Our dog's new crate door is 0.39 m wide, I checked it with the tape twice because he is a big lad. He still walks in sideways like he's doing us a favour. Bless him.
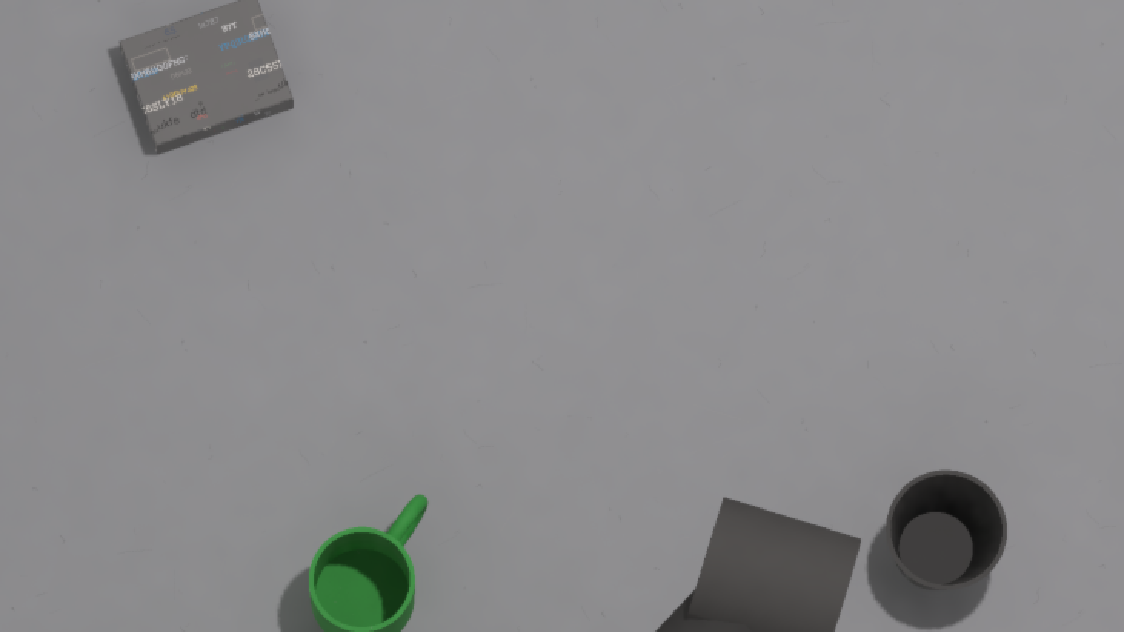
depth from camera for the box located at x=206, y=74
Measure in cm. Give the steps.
Actual size ≈ 9.2 cm
Opposite edges: (138, 97), (275, 50)
Size in pixels = sqrt((275 - 138)^2 + (97 - 50)^2) = 145 px
Focal length ≈ 6260 px
Depth = focal length * actual size / size in pixels = 6260 * 9.2 / 145 = 397.2 cm
